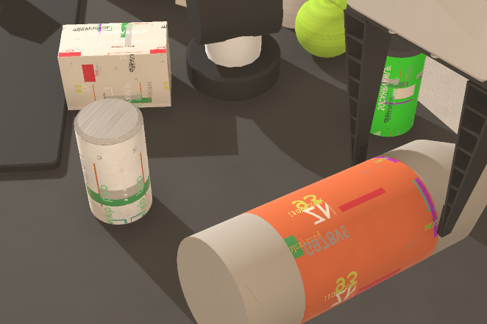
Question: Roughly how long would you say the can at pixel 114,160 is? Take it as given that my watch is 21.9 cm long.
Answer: 13.1 cm.

